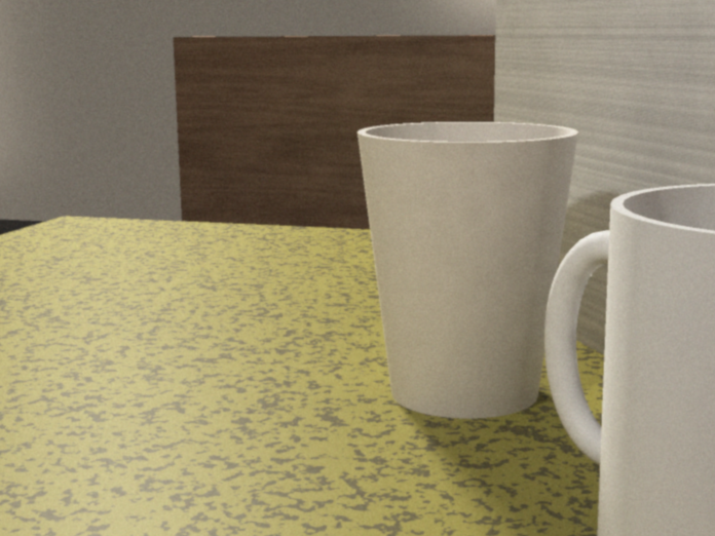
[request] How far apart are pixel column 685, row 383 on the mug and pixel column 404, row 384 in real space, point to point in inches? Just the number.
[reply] 8.1
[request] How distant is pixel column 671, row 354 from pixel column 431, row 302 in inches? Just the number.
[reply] 7
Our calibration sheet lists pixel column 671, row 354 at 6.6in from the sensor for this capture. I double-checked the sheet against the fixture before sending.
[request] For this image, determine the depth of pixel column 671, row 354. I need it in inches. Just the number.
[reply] 6.6
